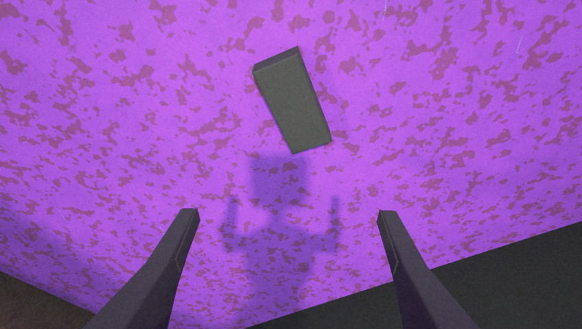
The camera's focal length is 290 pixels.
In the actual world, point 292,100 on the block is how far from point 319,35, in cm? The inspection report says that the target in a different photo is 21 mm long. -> 4.9 centimetres
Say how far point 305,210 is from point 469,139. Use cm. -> 17.2 centimetres
